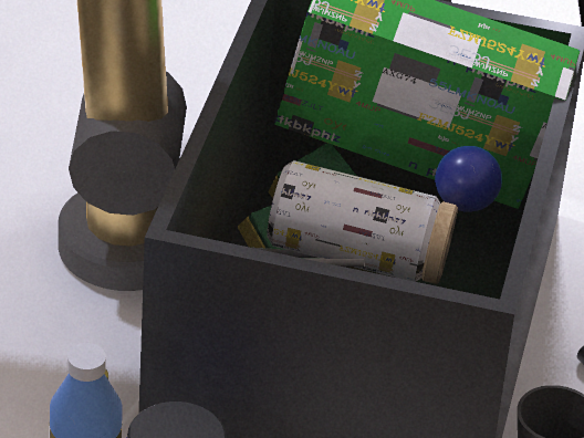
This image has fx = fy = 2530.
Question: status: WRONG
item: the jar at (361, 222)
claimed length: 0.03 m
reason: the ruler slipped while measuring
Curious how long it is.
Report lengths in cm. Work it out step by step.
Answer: Distance ≈ 212.6 cm
Edges: (274, 201), (449, 245)
Apparent size = √((449 - 274)² + (245 - 201)²) = 180 px
Physical size = distance · apparent size / focal length = 212.6 · 180 / 2530 = 15.1 cm
